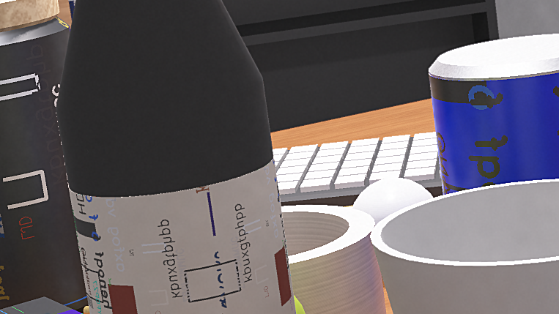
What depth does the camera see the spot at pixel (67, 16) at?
181.4 cm
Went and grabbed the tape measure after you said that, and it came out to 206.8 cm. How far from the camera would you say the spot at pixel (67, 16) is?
206.8 cm
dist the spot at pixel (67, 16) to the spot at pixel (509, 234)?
156.2 cm
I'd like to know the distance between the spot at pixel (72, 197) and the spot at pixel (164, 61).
5.9 cm
